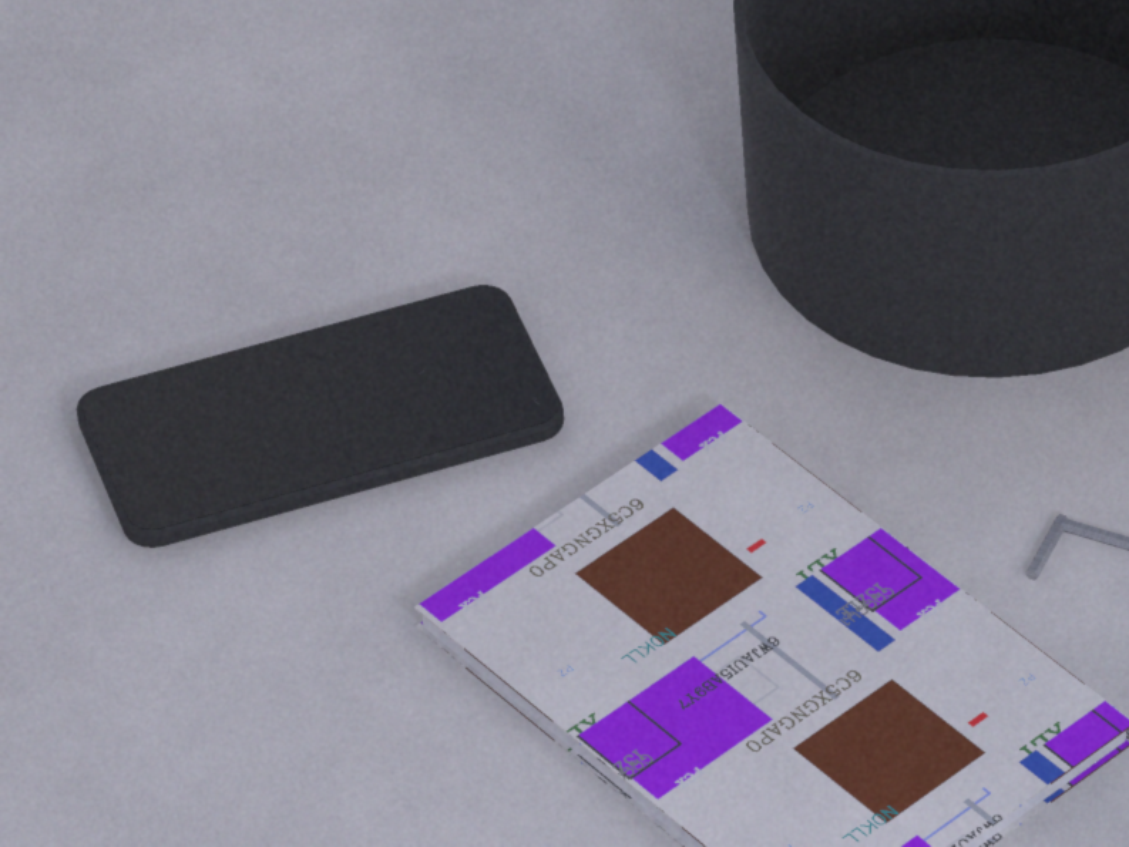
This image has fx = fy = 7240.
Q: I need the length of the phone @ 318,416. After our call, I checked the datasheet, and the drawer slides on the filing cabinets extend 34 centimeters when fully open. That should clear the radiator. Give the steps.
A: Depth ≈ 238.5 cm
Edges: (99, 475), (539, 355)
Apparent size = √((539 - 99)² + (475 - 355)²) = 456 px
Real size = depth × apparent size / focal length = 238.5 × 456 / 7240 = 15.0 cm
